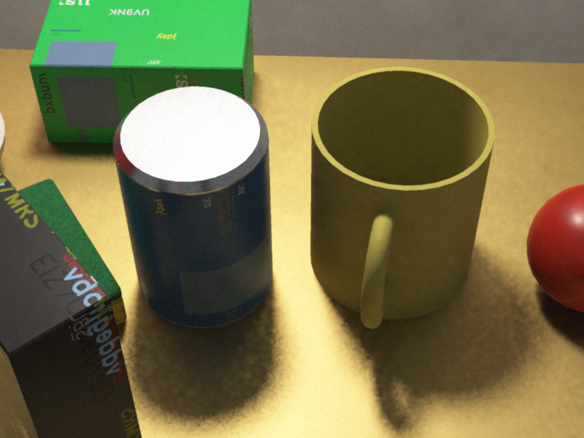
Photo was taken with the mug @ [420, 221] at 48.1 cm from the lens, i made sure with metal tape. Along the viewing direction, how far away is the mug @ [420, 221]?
48.1 cm

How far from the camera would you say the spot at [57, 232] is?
About 54.5 cm

